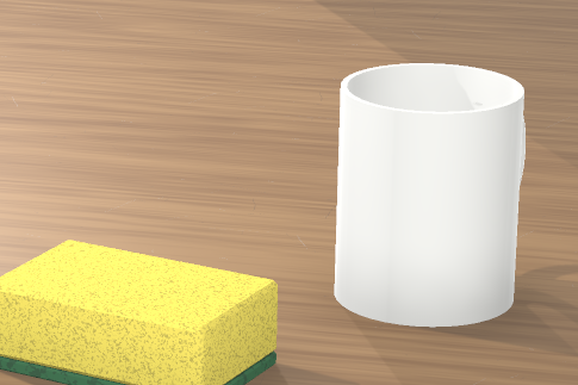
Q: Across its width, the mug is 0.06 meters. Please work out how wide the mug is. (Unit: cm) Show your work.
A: Physical size = 6.0 cm, as given
There's nothing to calculate: the width is 6.0 cm.
